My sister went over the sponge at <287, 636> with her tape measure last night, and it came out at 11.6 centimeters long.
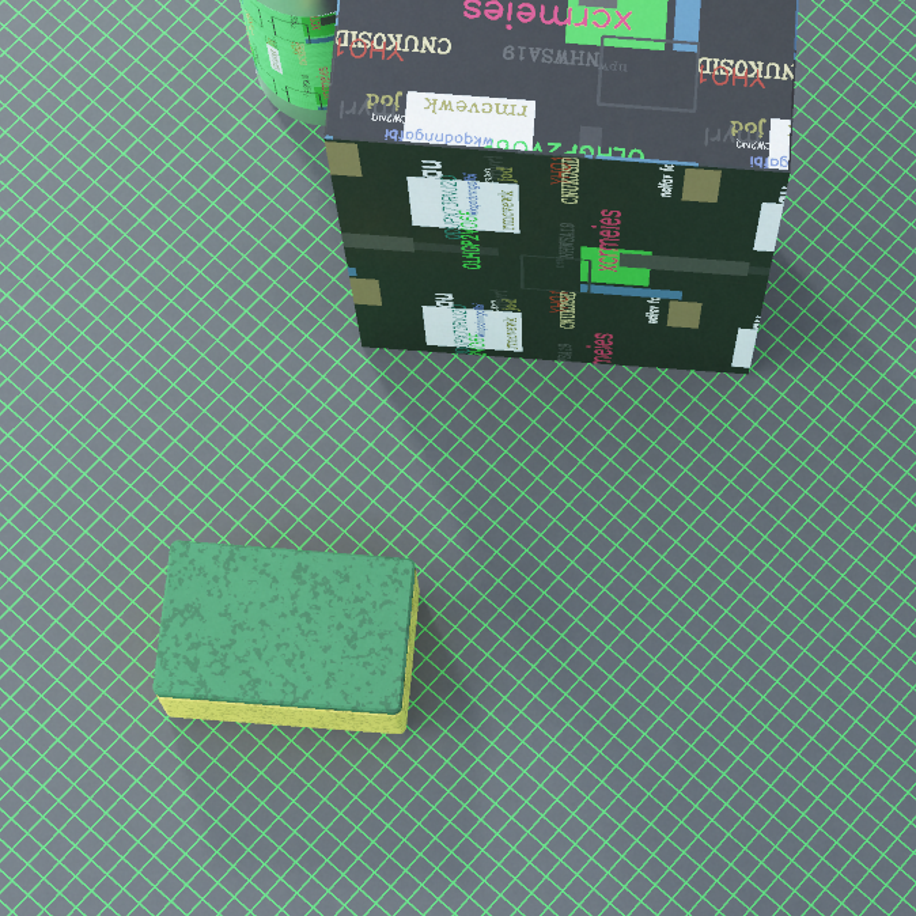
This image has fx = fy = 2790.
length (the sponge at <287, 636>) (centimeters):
11.6
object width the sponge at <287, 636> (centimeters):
8.2
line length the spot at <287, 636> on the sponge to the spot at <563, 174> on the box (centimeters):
26.7
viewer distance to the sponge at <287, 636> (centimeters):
128.5
